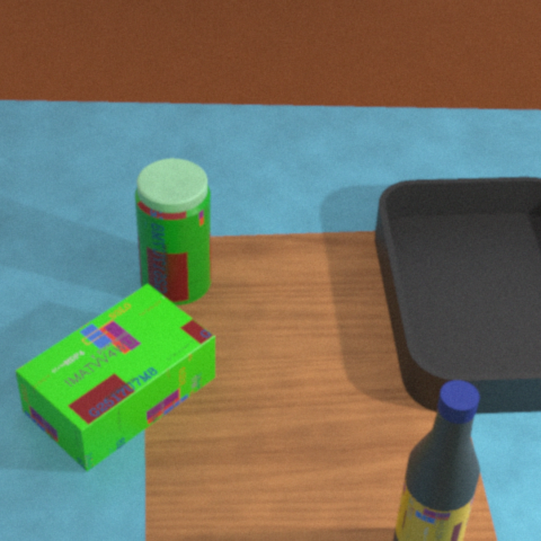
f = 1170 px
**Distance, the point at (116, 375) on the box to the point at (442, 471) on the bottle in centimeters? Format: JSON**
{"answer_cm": 34.7}

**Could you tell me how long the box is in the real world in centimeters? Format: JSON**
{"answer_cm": 18.7}

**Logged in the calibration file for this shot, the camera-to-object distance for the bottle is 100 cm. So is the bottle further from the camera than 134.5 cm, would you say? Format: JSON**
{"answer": false}

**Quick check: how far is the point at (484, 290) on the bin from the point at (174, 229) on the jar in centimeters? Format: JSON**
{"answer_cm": 38.3}

